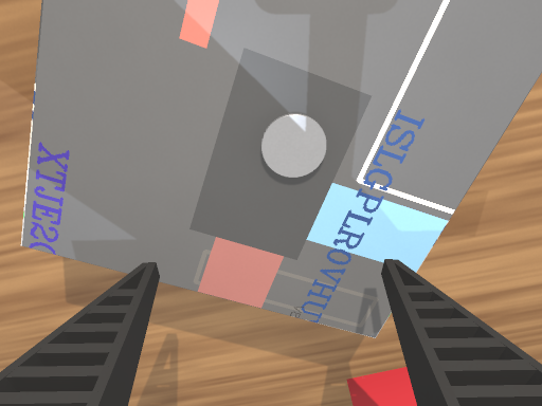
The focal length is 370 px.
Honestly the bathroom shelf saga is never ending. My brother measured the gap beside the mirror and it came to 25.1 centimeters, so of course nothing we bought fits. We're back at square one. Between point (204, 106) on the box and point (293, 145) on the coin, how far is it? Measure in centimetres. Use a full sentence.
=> Between point (293, 145) on the coin and point (204, 106) on the box, the distance is 2.8 centimeters.
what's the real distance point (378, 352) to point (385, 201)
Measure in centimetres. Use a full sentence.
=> Point (378, 352) and point (385, 201) are 10.3 centimeters apart.
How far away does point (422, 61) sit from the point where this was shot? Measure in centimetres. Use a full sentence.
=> The z-distance from the camera to point (422, 61) is 10.3 centimeters.
